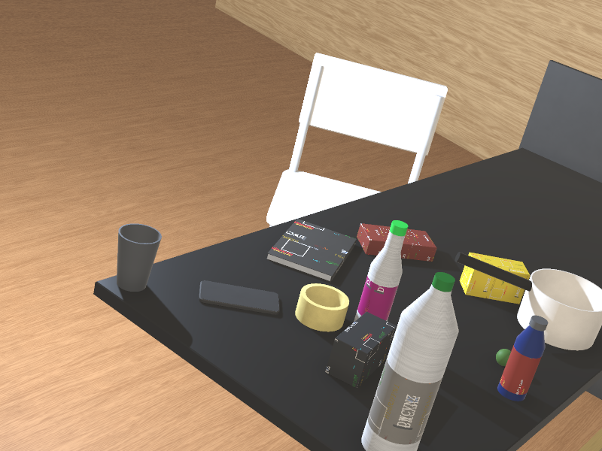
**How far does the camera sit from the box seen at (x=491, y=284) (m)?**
2.02 meters

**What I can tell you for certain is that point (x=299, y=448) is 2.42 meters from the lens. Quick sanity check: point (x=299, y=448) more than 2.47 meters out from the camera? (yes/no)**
No

